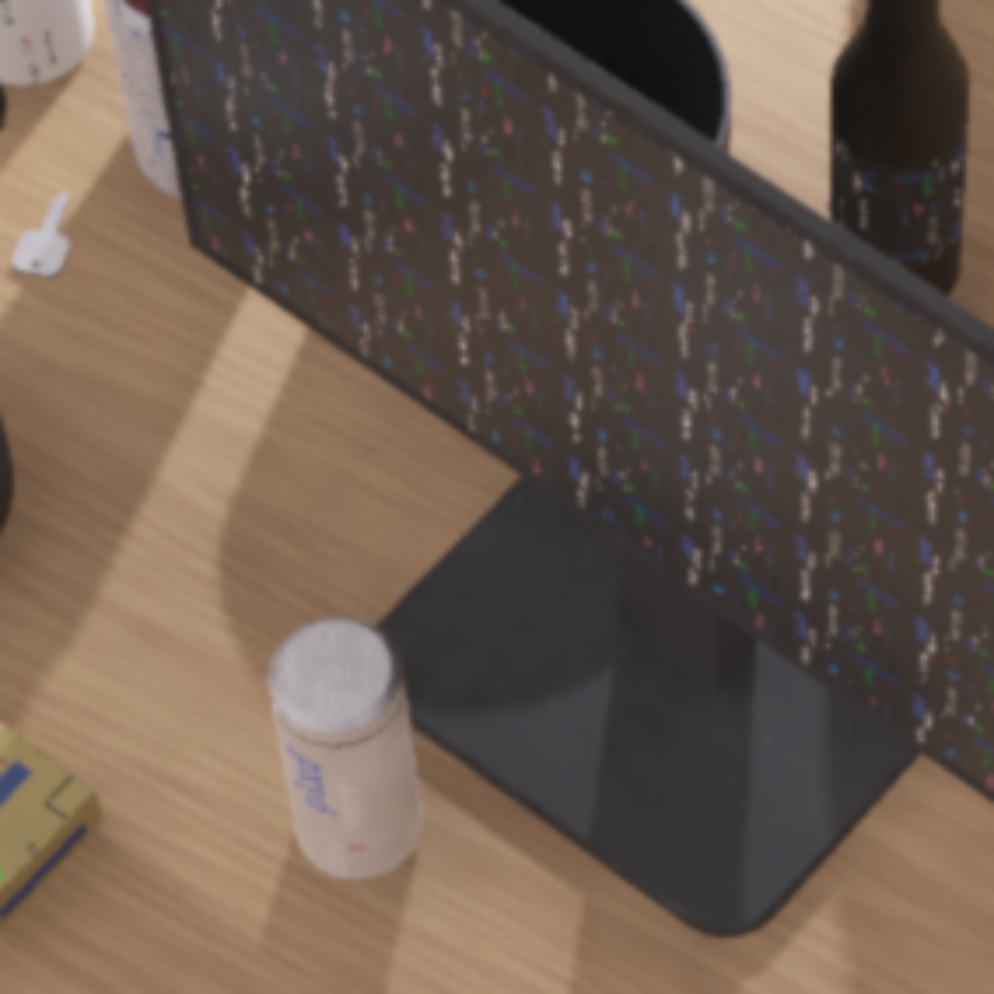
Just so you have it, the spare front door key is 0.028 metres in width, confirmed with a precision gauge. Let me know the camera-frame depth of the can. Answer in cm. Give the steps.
Actual span: about 5.1 cm
Edges: (284, 759), (412, 737)
Span in the image = sqrt((412 - 284)^2 + (759 - 737)^2) = 130 px
Focal length: about 4910 px
Depth = focal length * actual span / span in the image = 4910 * 5.1 / 130 = 192.6 cm
